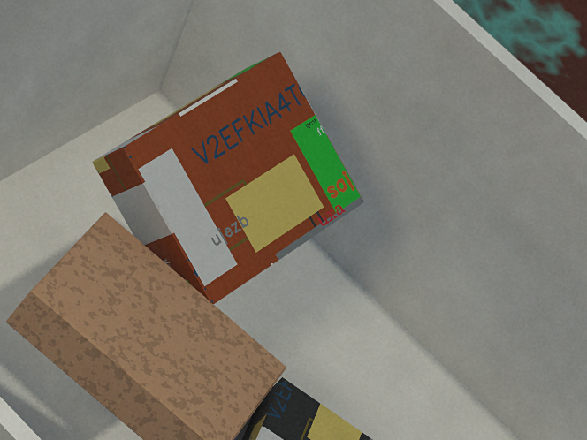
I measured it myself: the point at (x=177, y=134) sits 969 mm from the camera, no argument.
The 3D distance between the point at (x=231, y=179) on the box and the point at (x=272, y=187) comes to 20 mm.
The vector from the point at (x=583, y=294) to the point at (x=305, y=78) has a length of 164 mm.
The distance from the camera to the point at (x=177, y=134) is 969 mm.
